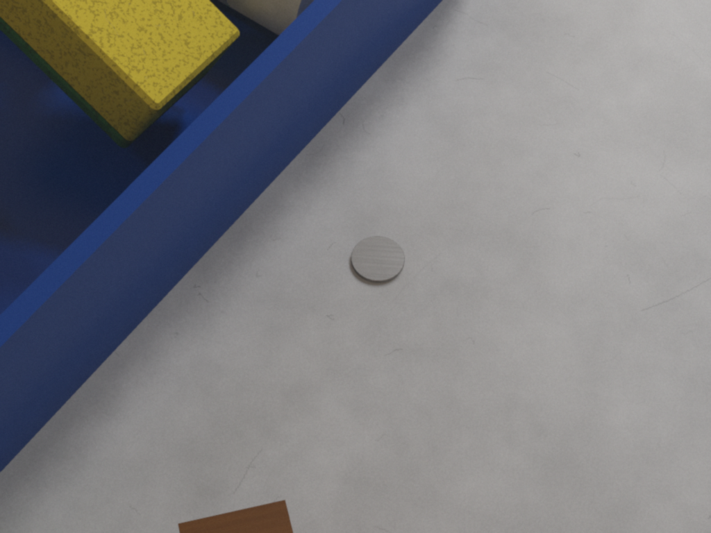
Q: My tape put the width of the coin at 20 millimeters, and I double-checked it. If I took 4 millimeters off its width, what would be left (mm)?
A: That comes to 16 millimeters.
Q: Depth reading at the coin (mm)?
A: The coin has a depth from the camera of 590 millimeters.
